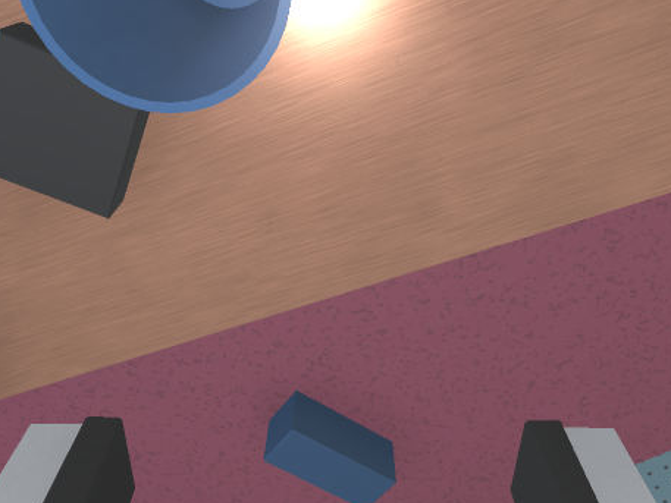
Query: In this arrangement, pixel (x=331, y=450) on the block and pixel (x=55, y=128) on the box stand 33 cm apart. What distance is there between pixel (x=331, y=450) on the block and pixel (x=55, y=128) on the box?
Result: 33 cm
